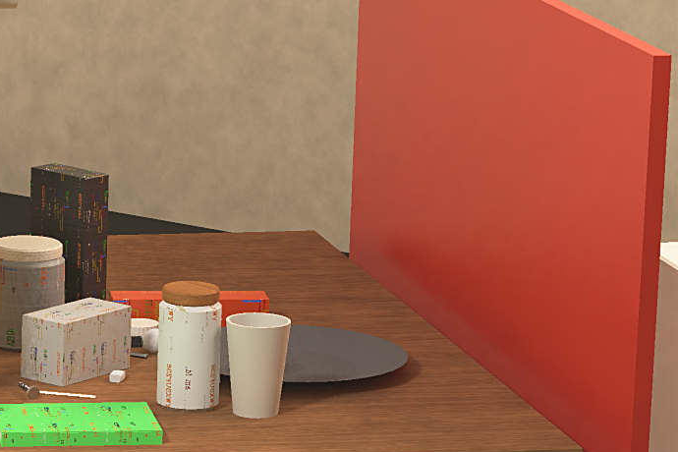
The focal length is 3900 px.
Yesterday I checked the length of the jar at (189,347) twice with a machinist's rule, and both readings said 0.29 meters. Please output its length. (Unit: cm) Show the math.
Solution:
Physical size = 29.0 cm (as stated)
There's nothing to calculate: the length is 29.0 cm.
